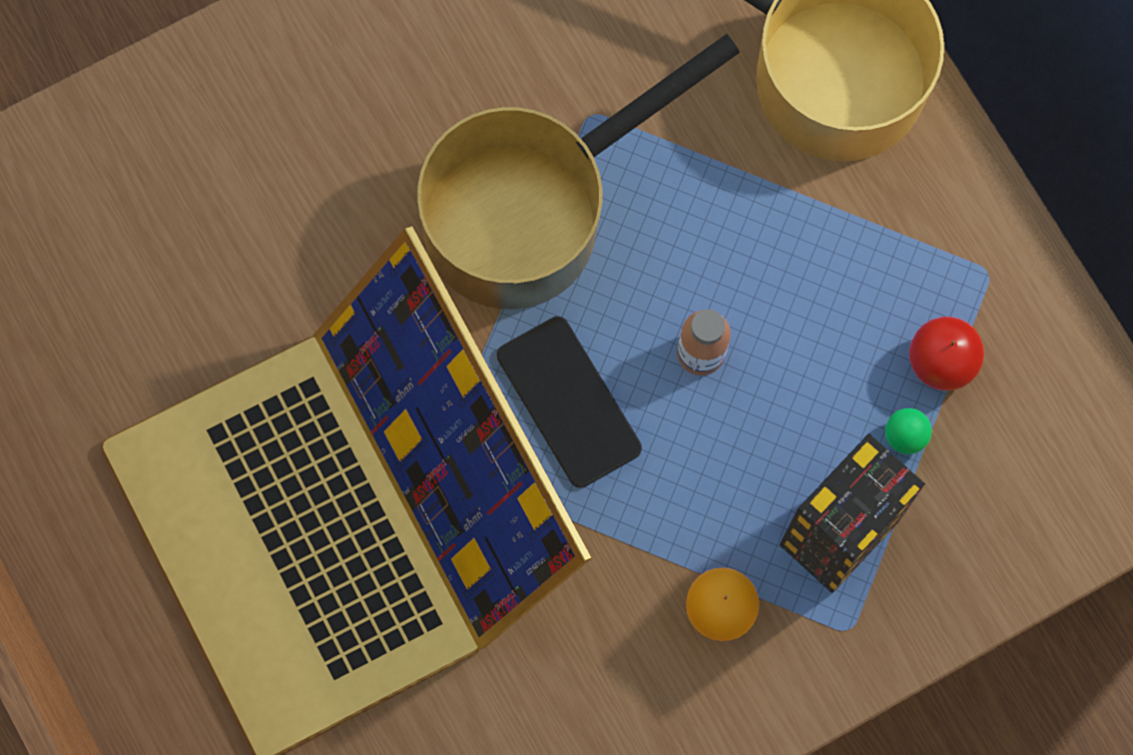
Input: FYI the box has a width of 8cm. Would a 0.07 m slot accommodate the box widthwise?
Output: no
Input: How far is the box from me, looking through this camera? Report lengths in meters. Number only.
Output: 2.69
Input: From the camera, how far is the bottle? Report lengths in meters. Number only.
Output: 2.82
